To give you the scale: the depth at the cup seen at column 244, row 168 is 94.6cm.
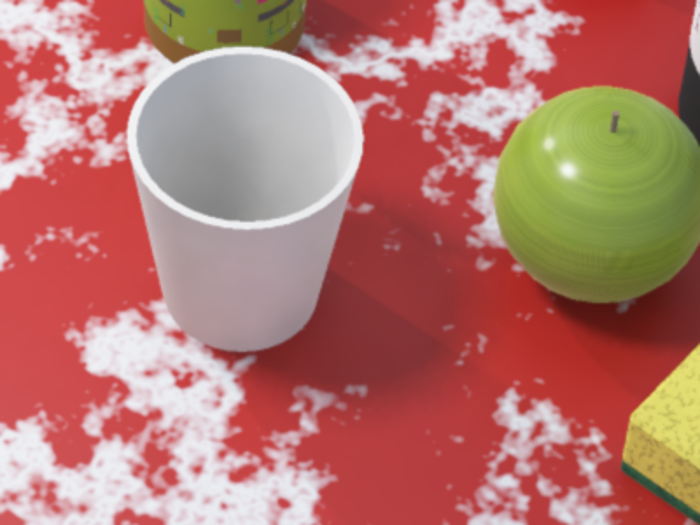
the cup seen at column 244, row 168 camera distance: 94.6cm.
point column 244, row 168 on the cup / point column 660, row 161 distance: 12cm.
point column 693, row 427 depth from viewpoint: 89.7cm.
